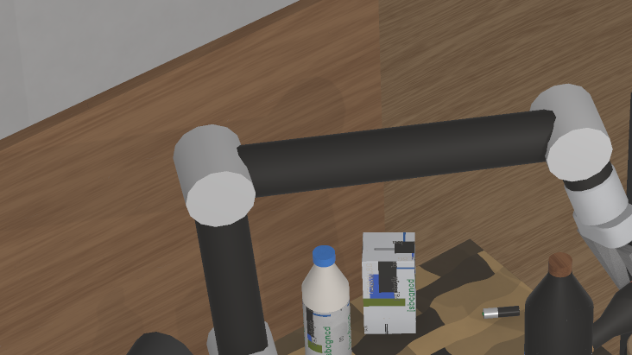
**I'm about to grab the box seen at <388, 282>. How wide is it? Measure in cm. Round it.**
7 cm

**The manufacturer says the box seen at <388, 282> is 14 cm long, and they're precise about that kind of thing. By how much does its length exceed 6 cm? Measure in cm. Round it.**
8 cm

